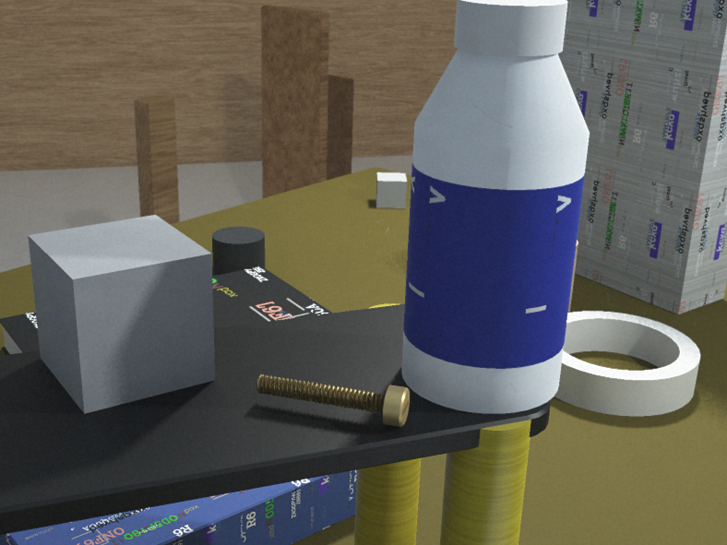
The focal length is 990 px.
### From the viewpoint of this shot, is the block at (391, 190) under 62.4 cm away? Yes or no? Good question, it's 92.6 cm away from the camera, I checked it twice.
No.

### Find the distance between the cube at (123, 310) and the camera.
Approximately 27.7 cm.

